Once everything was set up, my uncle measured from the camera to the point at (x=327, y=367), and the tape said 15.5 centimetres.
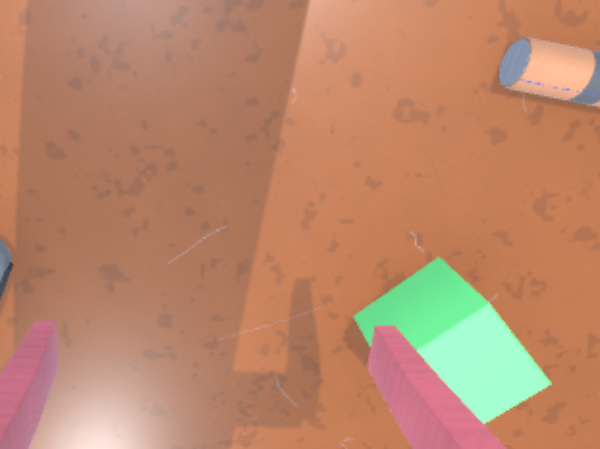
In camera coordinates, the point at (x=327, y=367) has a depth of 15.5 centimetres.
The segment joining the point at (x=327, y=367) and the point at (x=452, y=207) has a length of 5.4 centimetres.
